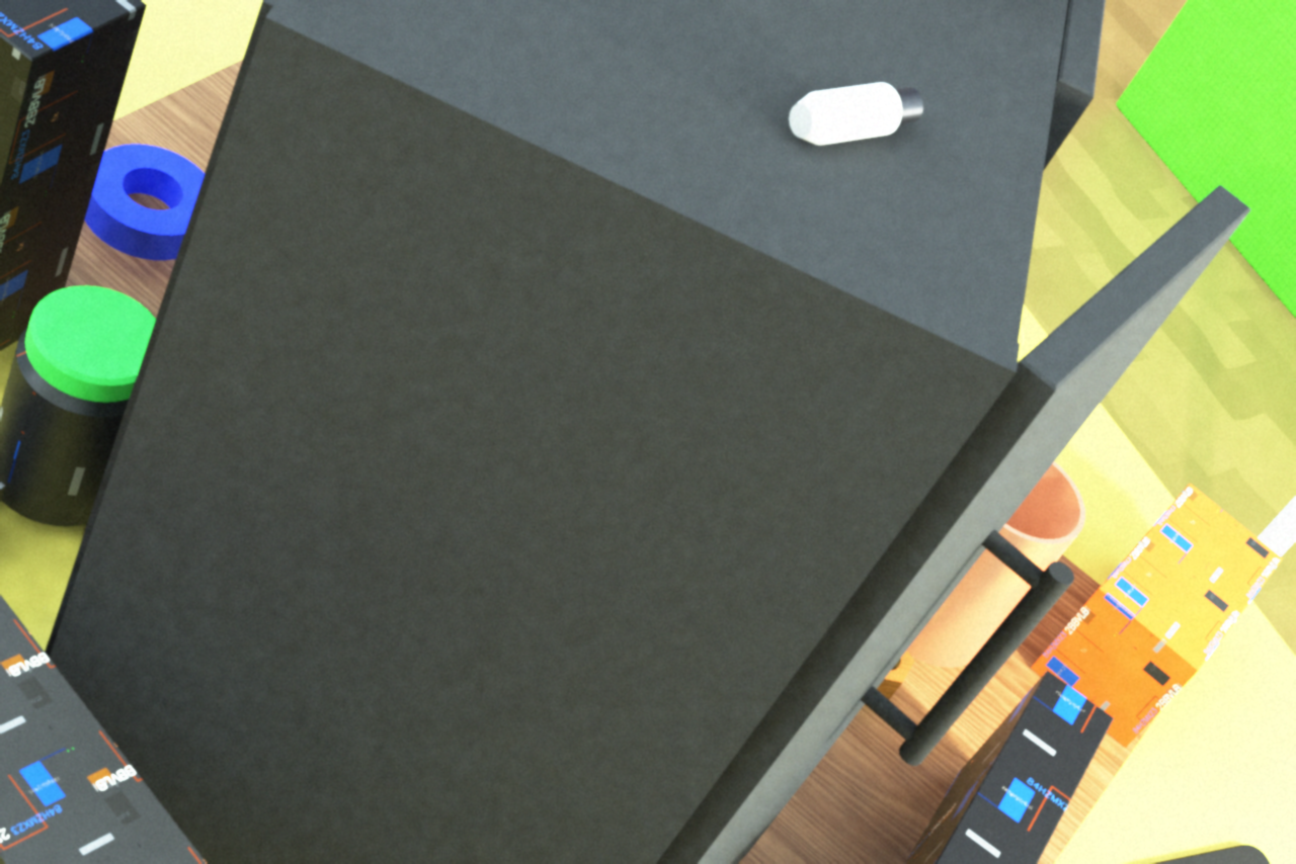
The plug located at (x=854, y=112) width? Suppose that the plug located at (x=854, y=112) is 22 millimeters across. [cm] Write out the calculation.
Physical span = 2.2 cm, as given
So the width is 2.2 cm.
